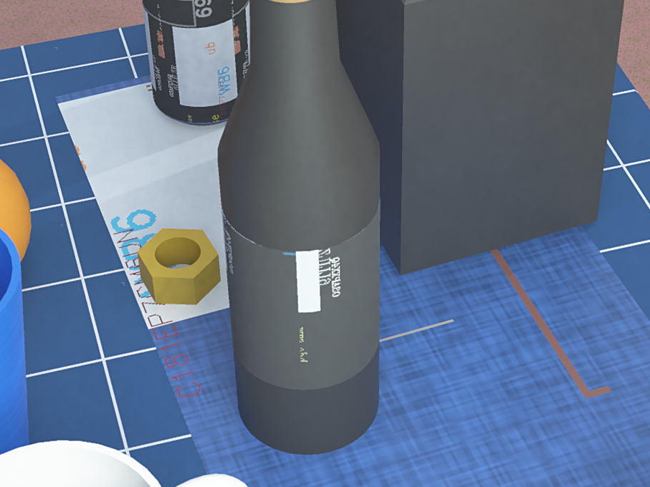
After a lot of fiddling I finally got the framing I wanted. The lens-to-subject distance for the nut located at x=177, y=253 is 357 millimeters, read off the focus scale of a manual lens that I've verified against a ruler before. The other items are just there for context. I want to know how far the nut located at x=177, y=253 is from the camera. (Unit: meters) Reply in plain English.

The nut located at x=177, y=253 sits 0.357m from the camera.

